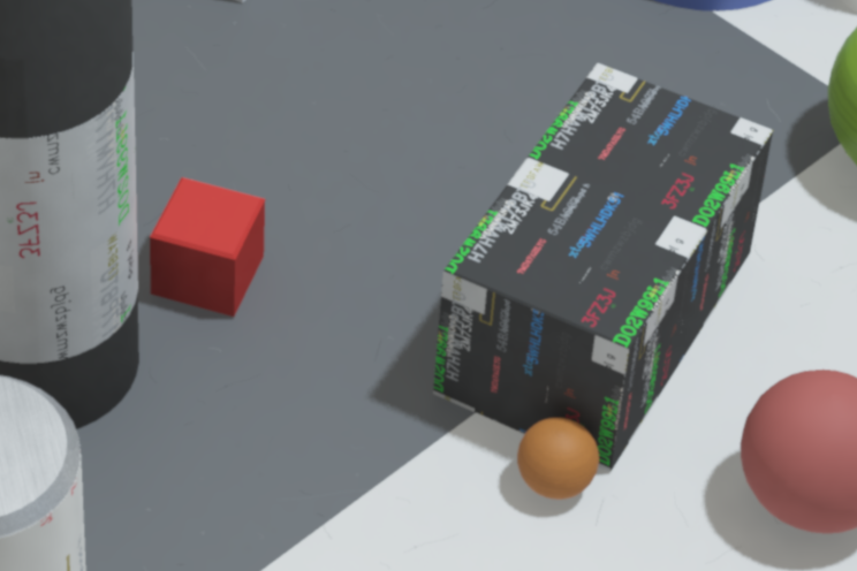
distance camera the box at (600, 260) around 102 cm
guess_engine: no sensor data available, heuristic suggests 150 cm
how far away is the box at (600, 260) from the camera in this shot around 102 cm
